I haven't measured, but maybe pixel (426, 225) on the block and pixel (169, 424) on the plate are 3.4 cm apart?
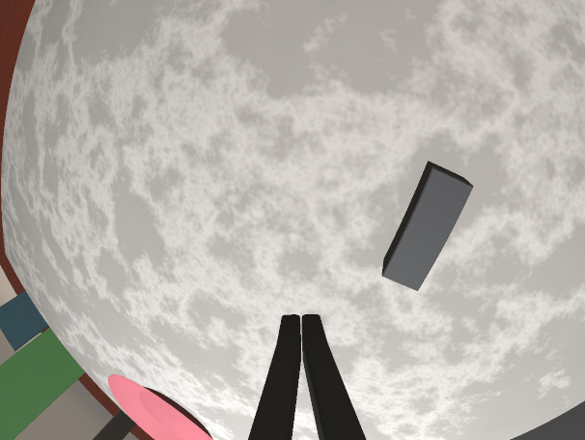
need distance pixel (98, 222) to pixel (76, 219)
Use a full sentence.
The vector from pixel (98, 222) to pixel (76, 219) has a length of 3.9 cm.
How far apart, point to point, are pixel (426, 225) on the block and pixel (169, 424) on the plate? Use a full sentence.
Between pixel (426, 225) on the block and pixel (169, 424) on the plate, the distance is 39.4 cm.
